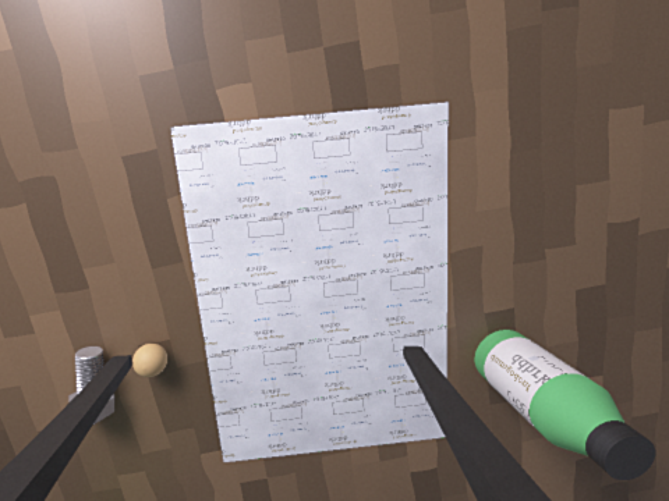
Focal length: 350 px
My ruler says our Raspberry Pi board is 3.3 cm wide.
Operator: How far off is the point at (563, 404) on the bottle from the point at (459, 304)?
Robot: ~9.8 cm
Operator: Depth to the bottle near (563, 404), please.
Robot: The depth is 24.7 cm.
